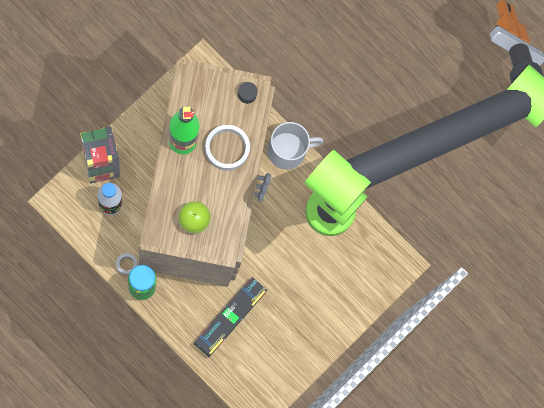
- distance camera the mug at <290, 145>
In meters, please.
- It's roughly 3.7 m from the lens.
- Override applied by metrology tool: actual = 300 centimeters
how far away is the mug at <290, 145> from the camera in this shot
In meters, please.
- I'll go with the given 3 m.
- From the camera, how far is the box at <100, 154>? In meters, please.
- Depth: 2.81 m.
